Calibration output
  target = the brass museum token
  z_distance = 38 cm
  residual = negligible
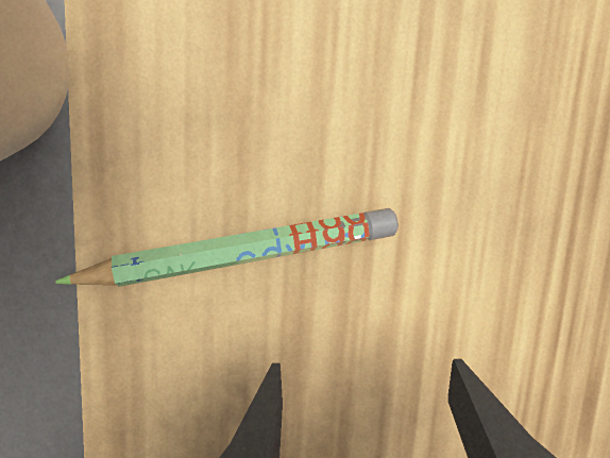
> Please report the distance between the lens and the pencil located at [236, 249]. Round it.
It's roughly 14 cm from the lens.
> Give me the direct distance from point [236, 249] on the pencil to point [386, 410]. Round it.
Estimated: 9 cm.
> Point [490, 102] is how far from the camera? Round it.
Around 16 cm.
